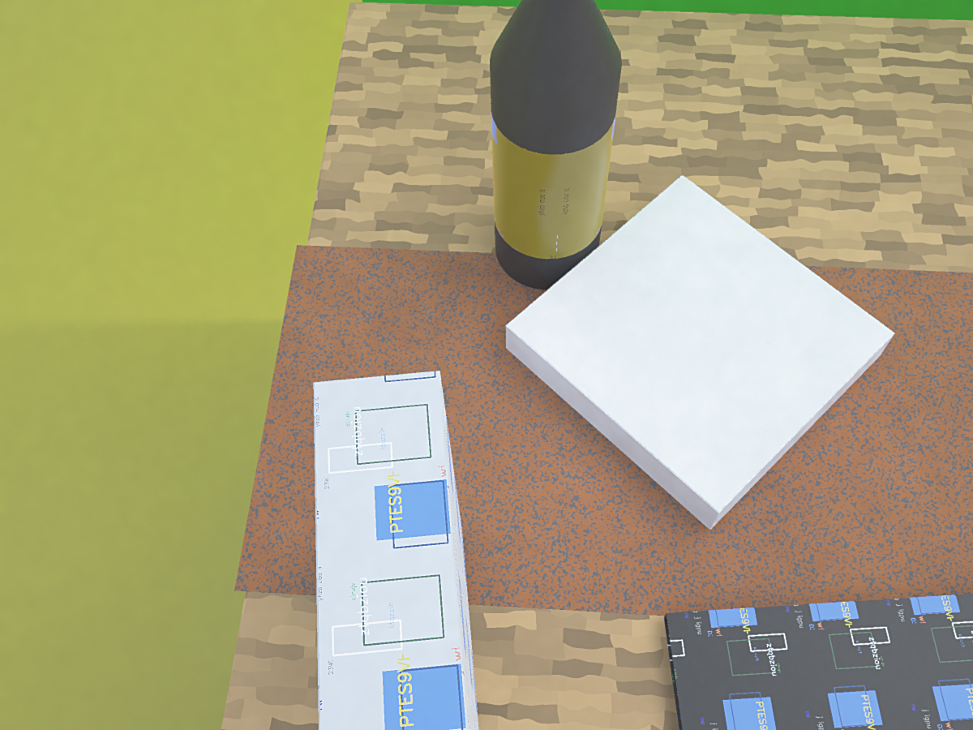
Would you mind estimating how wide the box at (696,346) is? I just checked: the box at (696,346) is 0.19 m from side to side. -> 0.19 m
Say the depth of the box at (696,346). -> 0.696 m
